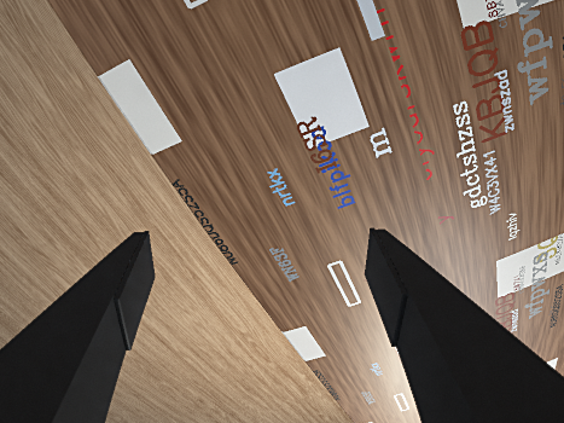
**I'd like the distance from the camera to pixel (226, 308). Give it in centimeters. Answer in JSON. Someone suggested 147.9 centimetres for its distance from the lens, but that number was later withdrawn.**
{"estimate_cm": 167.1}

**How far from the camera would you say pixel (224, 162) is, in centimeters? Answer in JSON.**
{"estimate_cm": 22.8}

